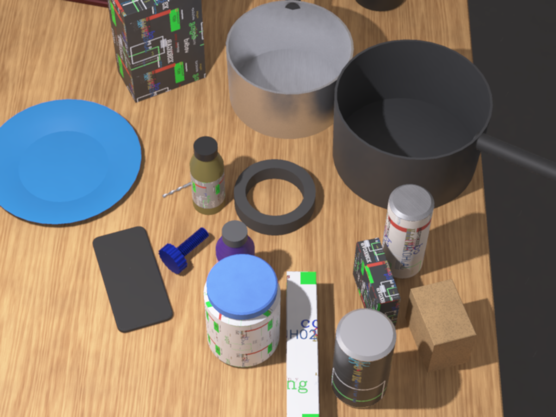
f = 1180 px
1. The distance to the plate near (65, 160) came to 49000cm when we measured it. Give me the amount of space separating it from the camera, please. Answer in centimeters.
I think there's been a mix-up: it looks like 156cm, not 49000cm.
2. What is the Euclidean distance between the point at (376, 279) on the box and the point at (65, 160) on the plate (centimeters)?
Approx. 46cm.
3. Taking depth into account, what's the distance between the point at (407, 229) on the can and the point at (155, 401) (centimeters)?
Approx. 36cm.
